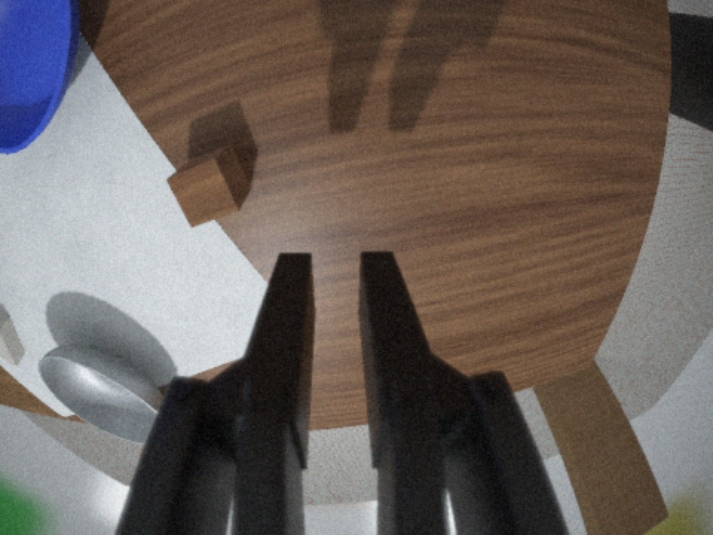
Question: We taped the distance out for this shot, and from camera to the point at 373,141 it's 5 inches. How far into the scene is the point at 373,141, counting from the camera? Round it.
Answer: 5 inches

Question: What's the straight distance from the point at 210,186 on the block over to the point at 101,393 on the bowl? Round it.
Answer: 10 inches

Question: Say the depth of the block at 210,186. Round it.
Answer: 4 inches

